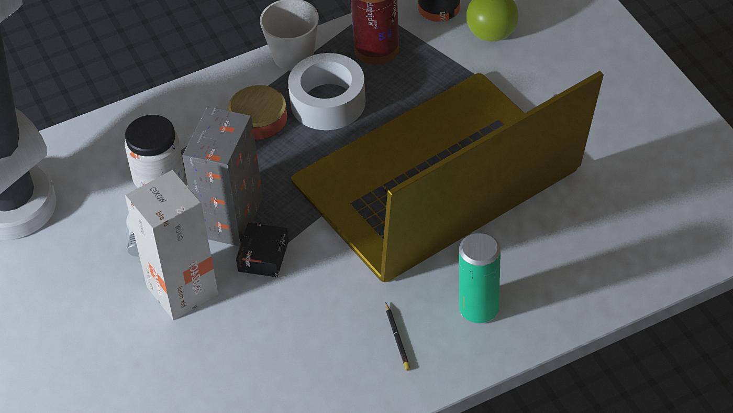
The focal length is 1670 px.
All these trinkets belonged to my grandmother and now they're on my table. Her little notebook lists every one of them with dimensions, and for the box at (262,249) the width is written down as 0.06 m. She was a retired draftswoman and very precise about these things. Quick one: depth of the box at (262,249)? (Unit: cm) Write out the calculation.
Real size = 6.0 cm (your figure)
Edge pixels: (240, 246), (285, 253)
Size in pixels = sqrt((285 - 240)^2 + (253 - 246)^2) = 46 px
Distance from the camera = focal length * real size / size in pixels = 1670 * 6.0 / 46 = 217.8 cm
